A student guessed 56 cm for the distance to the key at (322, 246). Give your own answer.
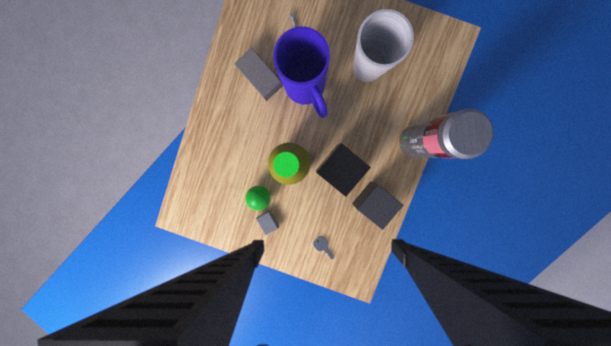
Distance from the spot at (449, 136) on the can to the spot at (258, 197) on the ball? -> 25.9 cm
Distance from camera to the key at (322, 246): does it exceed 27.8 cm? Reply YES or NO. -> YES
